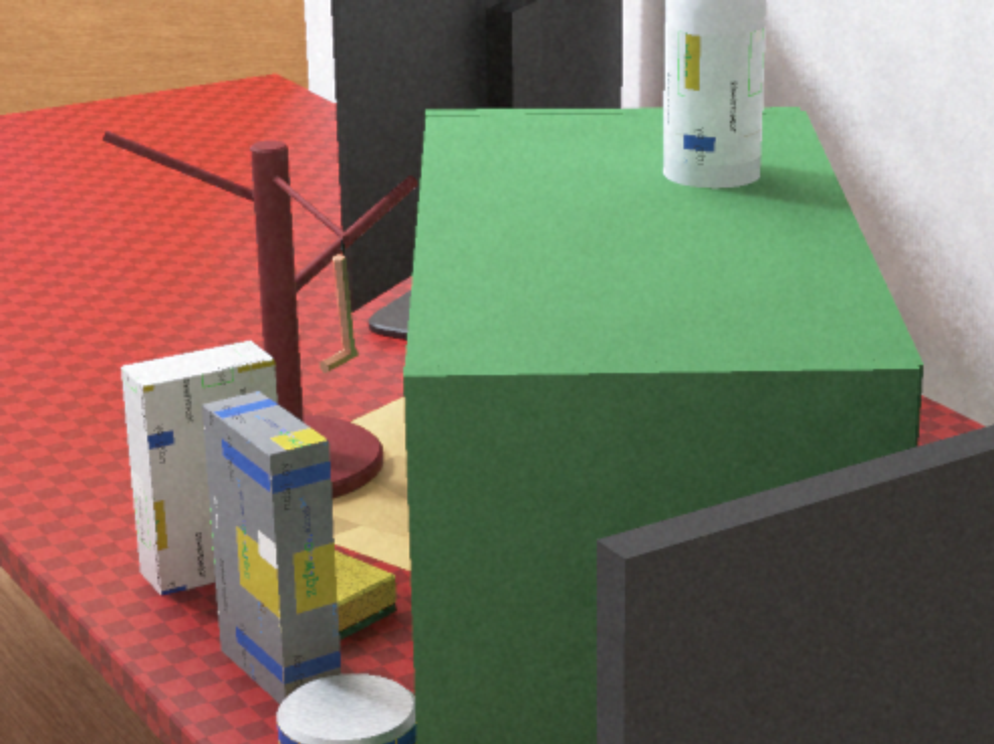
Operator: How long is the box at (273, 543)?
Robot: 19 cm
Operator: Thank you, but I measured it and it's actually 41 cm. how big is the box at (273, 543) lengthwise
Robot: 41 cm
